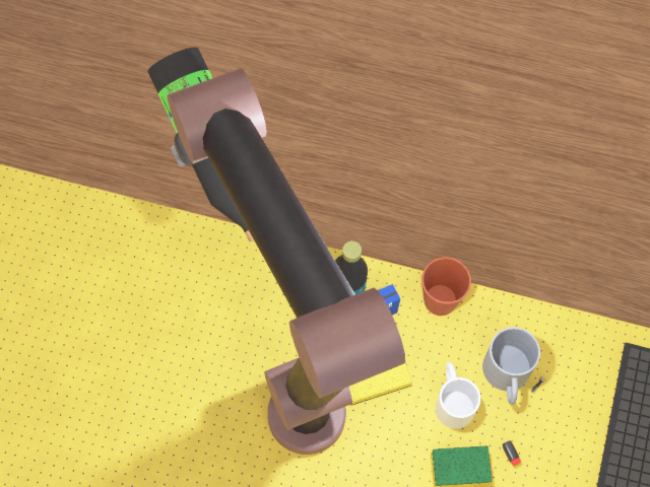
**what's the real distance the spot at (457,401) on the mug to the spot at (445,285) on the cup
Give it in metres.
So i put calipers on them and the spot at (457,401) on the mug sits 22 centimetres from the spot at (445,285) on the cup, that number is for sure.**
0.22m, going by the figure you gave.

